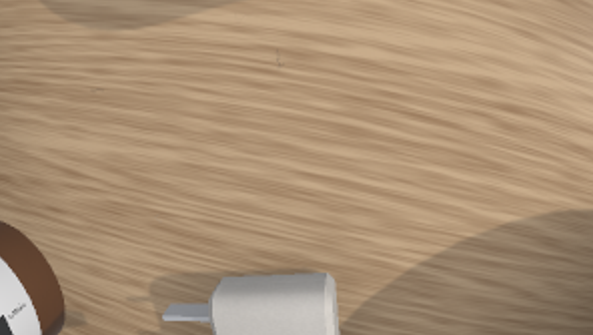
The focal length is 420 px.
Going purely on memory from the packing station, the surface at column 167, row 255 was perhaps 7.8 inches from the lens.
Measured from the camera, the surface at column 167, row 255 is 4.4 inches away.
